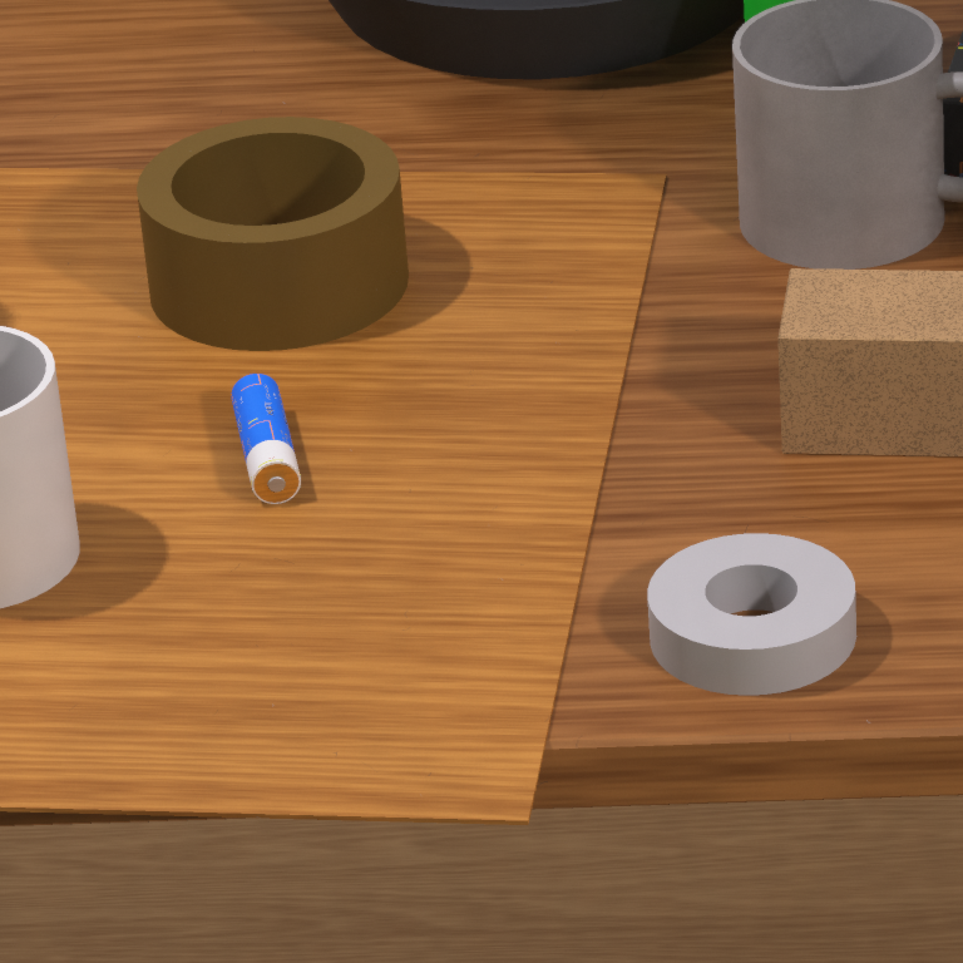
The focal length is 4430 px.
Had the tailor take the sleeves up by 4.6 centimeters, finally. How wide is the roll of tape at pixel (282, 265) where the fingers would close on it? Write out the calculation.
Distance ≈ 172.4 cm
Edges: (145, 249), (403, 218)
Size in the image = √((403 - 145)² + (249 - 218)²) = 260 px
Actual size = distance × size in the image / focal length = 172.4 × 260 / 4430 = 10.1 cm
